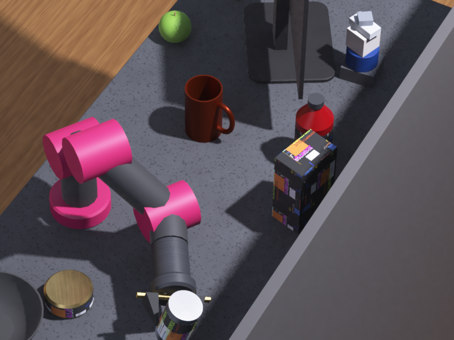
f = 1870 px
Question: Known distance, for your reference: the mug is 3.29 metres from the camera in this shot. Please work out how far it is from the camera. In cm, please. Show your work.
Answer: Depth = 329.0 cm (your figure)
No estimate is needed, so the answer is 329.0 cm.
